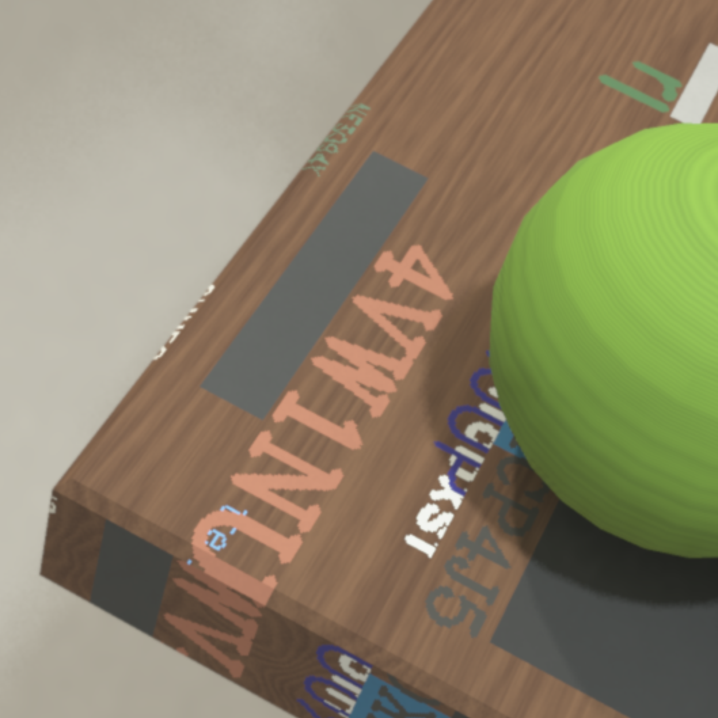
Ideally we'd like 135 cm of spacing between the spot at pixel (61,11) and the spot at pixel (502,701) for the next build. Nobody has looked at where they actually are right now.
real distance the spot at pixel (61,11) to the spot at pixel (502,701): 117 cm
